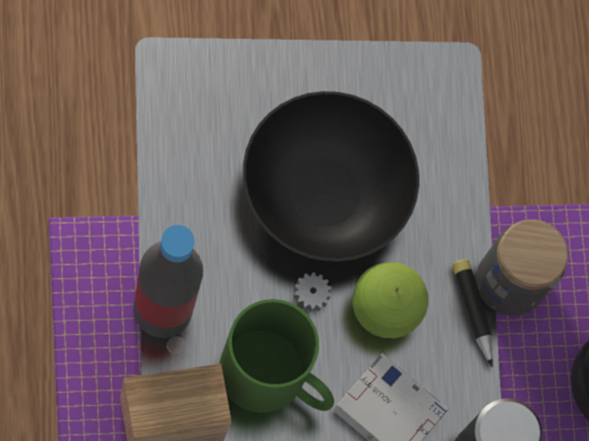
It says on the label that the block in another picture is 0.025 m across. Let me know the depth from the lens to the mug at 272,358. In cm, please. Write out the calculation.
Real size ~ 9.6 cm
Opposite edges: (222, 373), (318, 349)
Size in pixels = sqrt((318 - 222)**2 + (373 - 349)**2) = 99 px
Focal length ~ 2030 px
Depth = focal length * real size / size in pixels = 2030 * 9.6 / 99 = 196.8 cm
